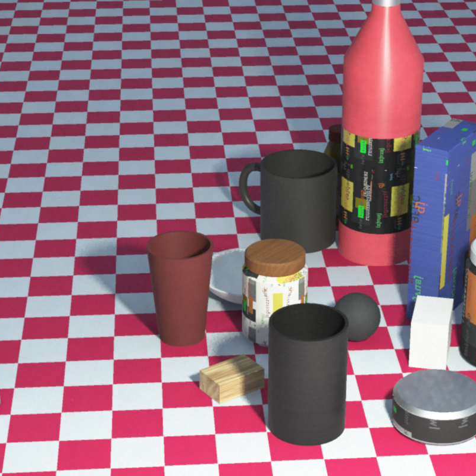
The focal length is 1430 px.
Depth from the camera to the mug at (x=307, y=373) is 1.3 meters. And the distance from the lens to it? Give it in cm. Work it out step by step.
Depth = 130.0 cm (as stated)
There's nothing to calculate: the depth is 130.0 cm.
